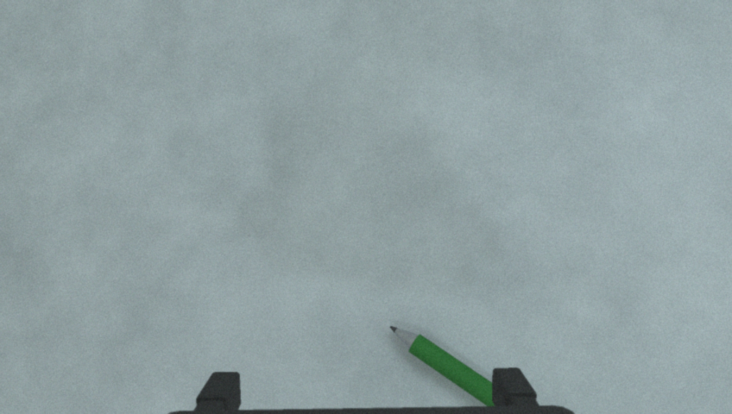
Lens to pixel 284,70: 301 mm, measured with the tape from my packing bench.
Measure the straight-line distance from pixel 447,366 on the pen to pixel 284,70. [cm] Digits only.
17.9
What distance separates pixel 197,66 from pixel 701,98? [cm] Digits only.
26.2
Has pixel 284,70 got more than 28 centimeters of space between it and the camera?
Yes.
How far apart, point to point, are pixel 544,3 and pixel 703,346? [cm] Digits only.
17.5
